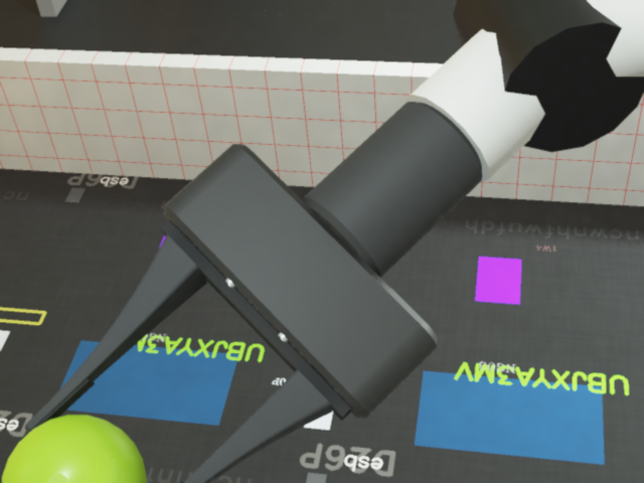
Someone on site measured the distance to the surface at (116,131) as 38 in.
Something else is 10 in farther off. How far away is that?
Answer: 48 in
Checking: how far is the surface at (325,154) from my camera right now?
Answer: roughly 37.1 in
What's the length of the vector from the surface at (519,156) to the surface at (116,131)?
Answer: roughly 15.1 in
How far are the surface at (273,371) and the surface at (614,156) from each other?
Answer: roughly 14 in
